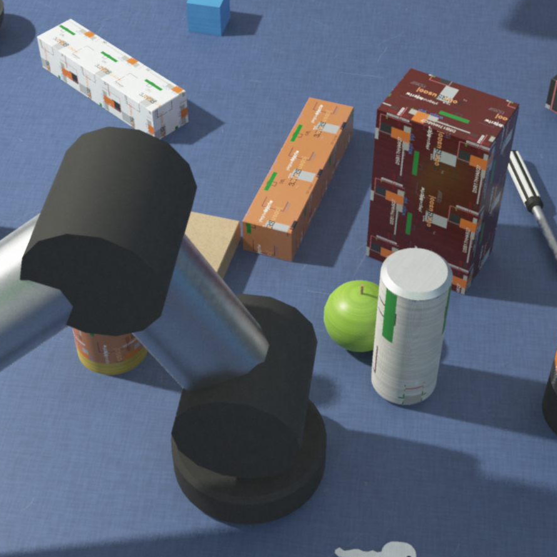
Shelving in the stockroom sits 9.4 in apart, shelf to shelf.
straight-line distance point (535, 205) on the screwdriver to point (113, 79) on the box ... 17.2 in
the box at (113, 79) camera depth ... 45.2 in
